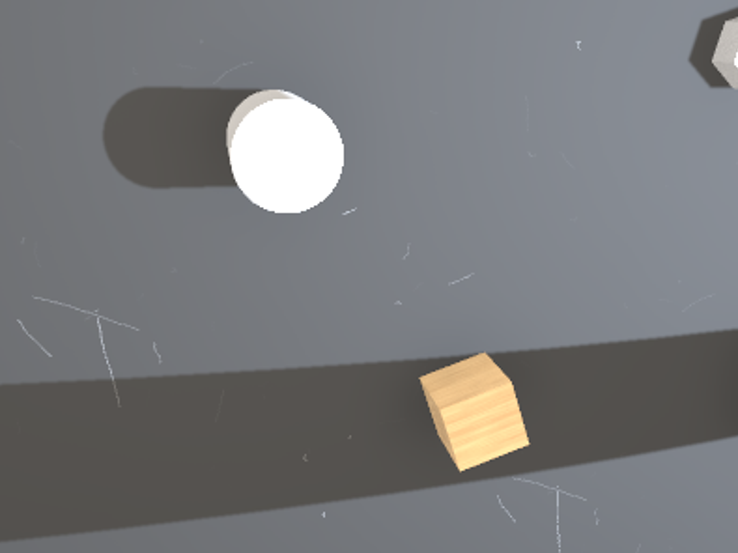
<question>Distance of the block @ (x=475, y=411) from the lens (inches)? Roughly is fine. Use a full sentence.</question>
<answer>Measured from the camera, the block @ (x=475, y=411) is 14 inches away.</answer>
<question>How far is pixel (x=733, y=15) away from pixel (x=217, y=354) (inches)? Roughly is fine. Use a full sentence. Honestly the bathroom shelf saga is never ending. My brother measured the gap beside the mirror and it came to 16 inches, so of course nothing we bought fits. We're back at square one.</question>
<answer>As the crow flies, pixel (x=733, y=15) to pixel (x=217, y=354) is 12 inches.</answer>
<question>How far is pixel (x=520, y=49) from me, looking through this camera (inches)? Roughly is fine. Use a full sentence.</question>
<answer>Pixel (x=520, y=49) sits 14 inches from the camera.</answer>
